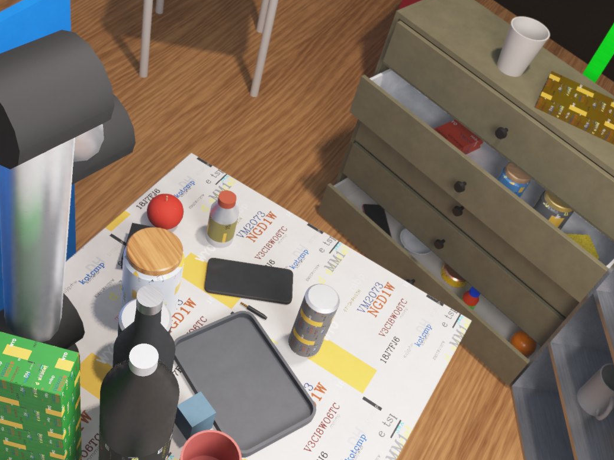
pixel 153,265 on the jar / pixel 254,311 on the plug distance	220 mm
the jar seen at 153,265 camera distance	1061 mm
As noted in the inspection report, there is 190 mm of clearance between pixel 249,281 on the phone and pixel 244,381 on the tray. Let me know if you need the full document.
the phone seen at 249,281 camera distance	1277 mm
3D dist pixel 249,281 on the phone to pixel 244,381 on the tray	190 mm
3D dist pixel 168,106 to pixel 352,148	705 mm
